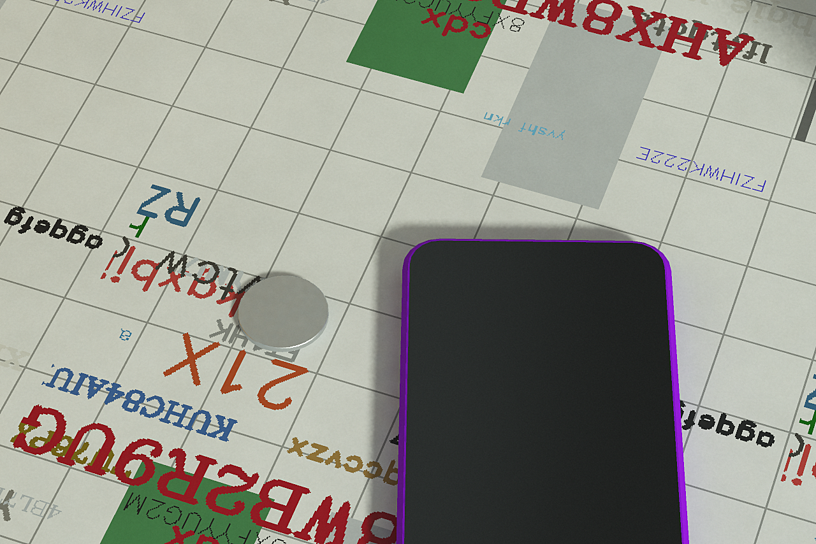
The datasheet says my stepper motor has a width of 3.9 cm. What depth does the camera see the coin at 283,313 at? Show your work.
Physical size ≈ 2.4 cm
Endpoints: (238, 313), (328, 313)
Size in the image = 328 − 238 = 90 px
Focal length ≈ 2330 px
Distance from the camera = focal length × physical size ÷ size in the image = 2330 × 2.4 ÷ 90 = 62.1 cm
